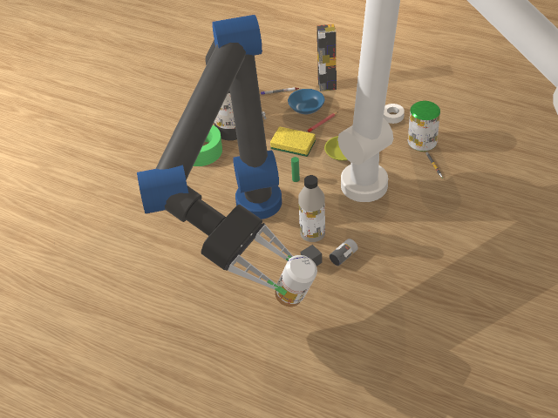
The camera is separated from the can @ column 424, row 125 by 207 centimeters.
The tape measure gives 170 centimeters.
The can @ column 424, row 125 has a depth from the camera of 170 centimeters.
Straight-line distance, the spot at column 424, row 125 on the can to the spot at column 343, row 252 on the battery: 34 centimeters.
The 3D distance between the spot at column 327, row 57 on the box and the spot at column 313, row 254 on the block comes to 52 centimeters.
